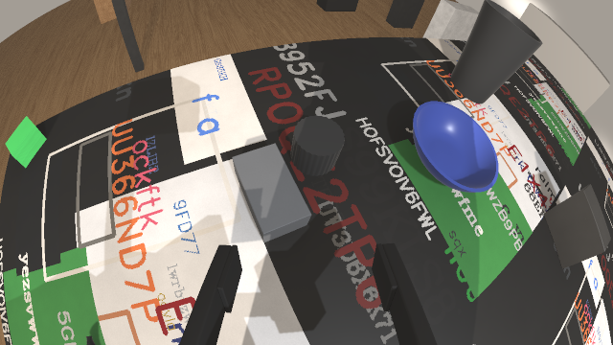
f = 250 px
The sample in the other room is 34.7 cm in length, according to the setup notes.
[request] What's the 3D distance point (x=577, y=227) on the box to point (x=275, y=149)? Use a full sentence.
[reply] The segment joining point (x=577, y=227) on the box and point (x=275, y=149) has a length of 30 cm.
